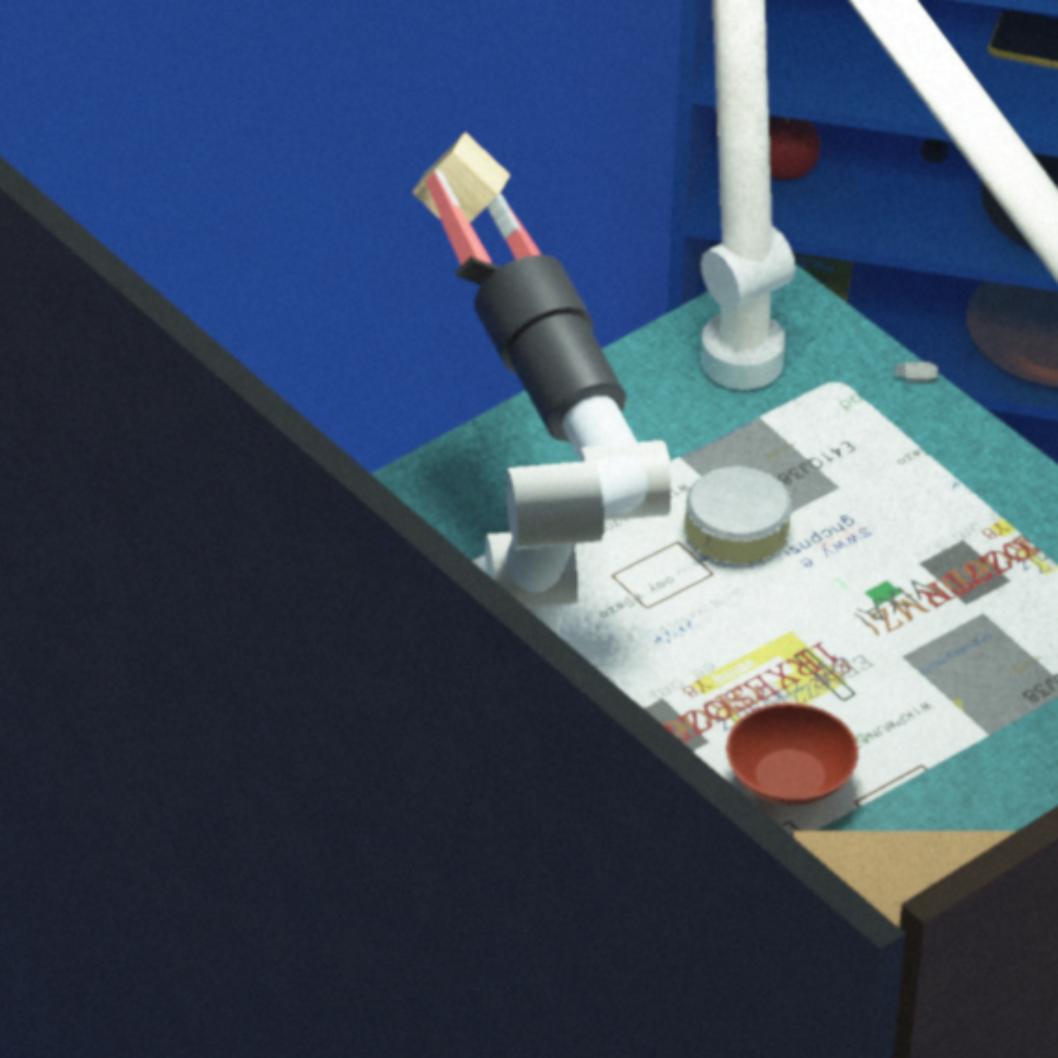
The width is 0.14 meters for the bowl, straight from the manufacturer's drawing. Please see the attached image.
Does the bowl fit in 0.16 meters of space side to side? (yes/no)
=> Yes
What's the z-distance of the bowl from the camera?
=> 5.34 meters
